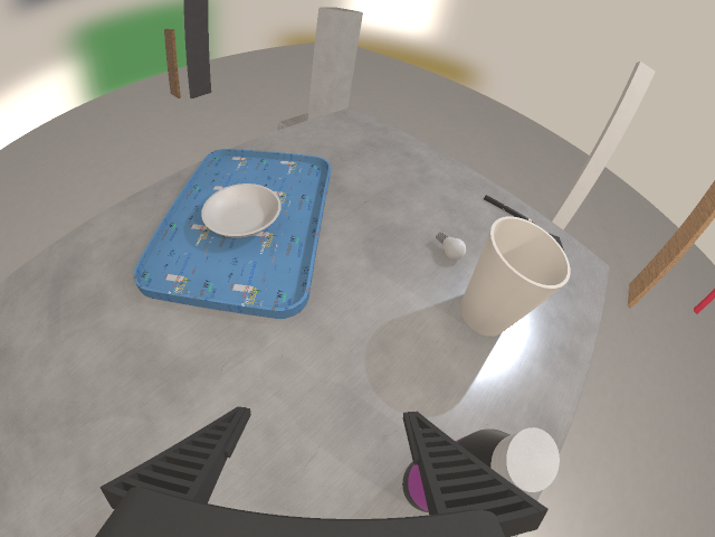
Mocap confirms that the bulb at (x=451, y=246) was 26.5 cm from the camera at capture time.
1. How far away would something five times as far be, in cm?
132.5
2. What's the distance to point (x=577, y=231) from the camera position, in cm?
163.2
